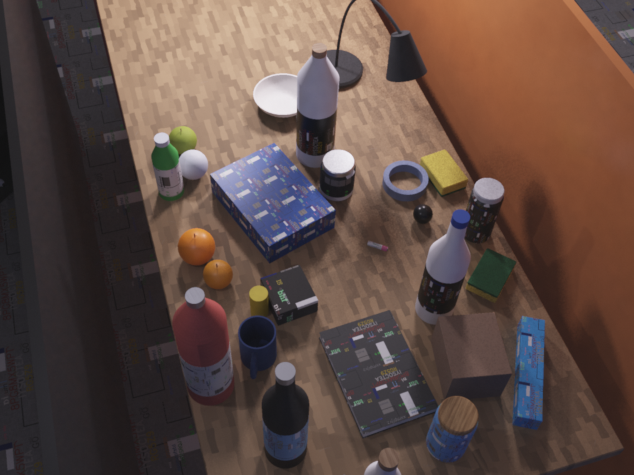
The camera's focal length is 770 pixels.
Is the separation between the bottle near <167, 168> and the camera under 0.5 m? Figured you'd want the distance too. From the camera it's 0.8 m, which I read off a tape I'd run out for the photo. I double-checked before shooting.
No.
